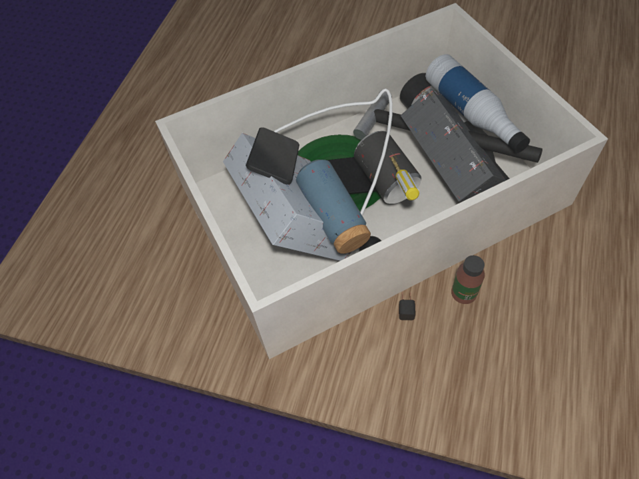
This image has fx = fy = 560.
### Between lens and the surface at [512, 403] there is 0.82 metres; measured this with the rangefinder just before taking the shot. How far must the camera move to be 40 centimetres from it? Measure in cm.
42 centimetres

